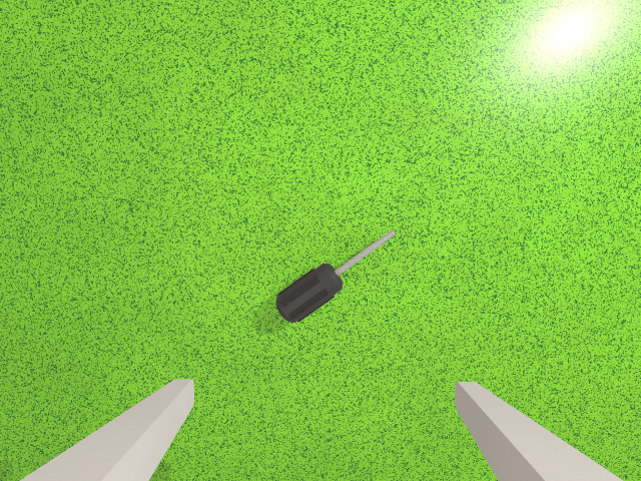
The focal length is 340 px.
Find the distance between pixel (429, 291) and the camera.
23.5 centimeters
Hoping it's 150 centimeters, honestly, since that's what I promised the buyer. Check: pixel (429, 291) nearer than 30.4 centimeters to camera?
yes
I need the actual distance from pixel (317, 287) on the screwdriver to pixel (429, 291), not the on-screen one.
8 centimeters
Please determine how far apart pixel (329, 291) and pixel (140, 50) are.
19.4 centimeters
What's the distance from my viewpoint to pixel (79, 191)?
22.7 centimeters
